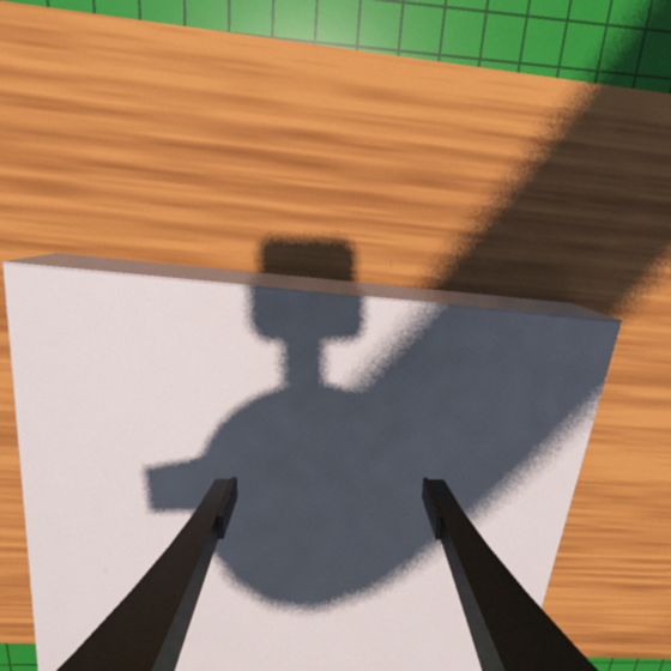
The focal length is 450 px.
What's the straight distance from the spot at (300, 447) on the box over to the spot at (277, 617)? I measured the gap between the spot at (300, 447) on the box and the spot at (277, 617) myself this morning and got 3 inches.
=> 3 inches
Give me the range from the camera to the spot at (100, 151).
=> 6.3 inches
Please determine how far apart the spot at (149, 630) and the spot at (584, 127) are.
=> 7.9 inches
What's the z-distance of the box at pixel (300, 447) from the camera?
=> 6.2 inches
